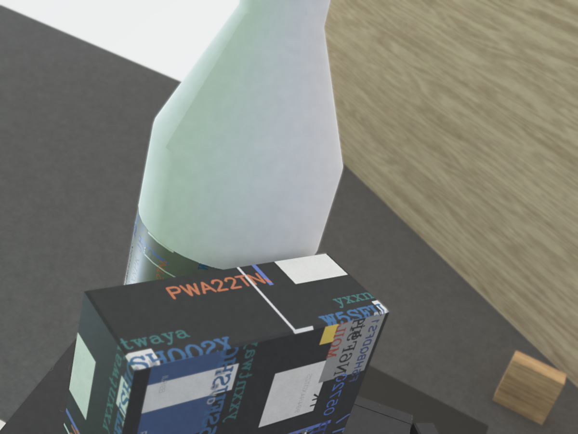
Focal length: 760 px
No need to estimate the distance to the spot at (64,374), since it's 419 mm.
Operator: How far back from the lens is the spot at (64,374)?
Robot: The depth is 419 mm.
